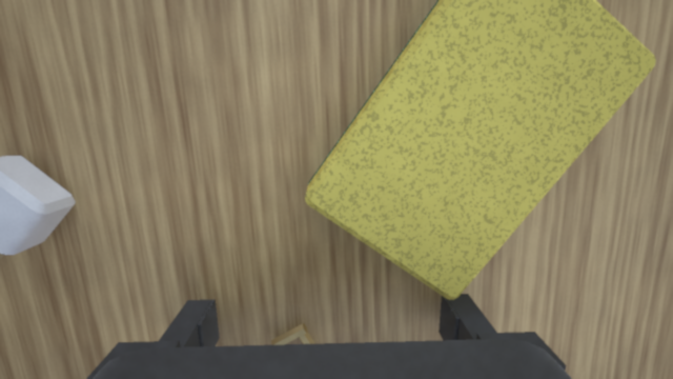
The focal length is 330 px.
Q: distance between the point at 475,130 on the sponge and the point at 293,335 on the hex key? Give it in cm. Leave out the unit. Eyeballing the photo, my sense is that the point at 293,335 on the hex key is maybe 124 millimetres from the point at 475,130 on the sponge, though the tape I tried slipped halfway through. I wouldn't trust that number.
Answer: 11
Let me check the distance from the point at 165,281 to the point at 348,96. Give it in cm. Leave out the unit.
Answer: 10.8
